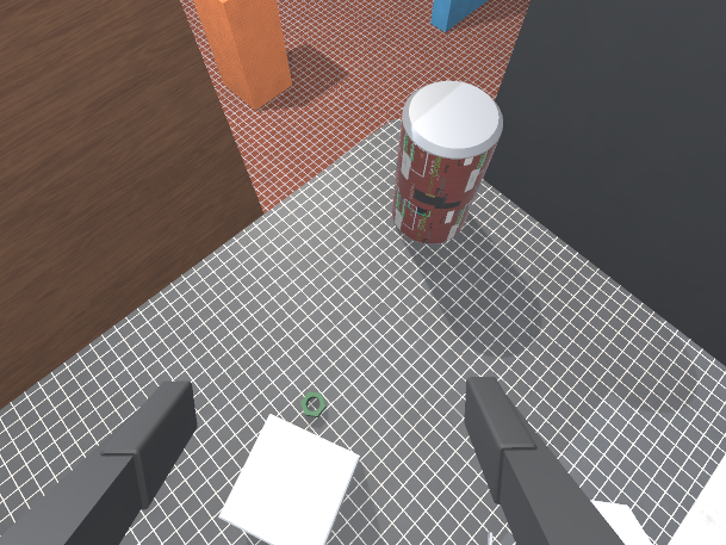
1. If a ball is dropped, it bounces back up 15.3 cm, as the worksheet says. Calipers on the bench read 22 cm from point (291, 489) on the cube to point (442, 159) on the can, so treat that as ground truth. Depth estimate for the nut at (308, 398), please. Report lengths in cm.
32 cm
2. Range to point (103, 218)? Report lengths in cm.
68.1 cm
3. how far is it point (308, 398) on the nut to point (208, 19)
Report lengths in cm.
144.8 cm
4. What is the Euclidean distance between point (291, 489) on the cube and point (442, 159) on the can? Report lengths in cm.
22 cm
